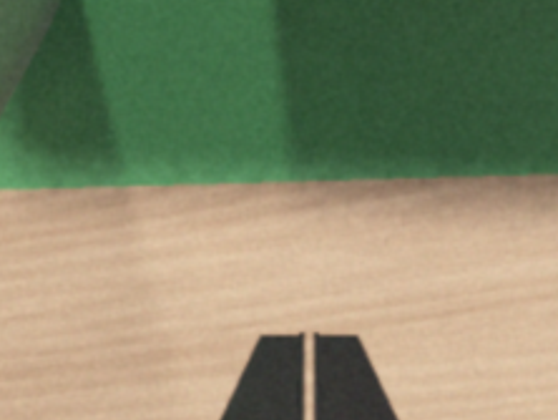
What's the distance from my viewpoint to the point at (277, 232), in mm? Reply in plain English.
The z-distance from the camera to the point at (277, 232) is 188 millimeters.
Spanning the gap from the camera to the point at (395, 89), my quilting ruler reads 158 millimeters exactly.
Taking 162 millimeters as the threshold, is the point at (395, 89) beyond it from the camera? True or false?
False
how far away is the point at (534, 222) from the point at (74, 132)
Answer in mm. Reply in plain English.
The 3D distance between the point at (74, 132) and the point at (534, 222) comes to 101 millimeters.
